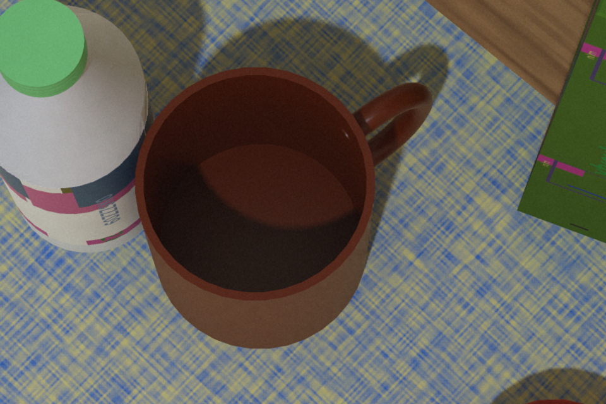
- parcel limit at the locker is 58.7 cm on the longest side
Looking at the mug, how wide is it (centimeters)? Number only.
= 8.7
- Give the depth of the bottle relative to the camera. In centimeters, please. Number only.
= 79.1
